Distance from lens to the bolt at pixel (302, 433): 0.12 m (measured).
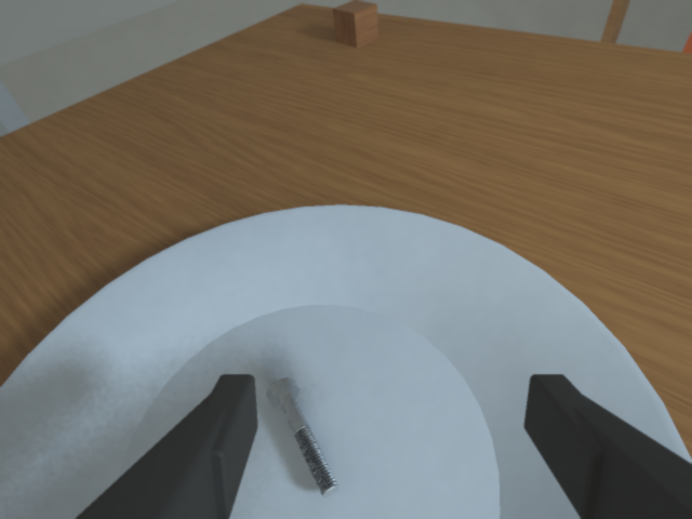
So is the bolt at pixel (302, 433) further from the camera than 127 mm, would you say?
no

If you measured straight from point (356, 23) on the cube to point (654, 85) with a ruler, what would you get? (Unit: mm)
219 mm

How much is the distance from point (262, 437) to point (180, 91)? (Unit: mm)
294 mm

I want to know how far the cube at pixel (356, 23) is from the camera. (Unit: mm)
342 mm

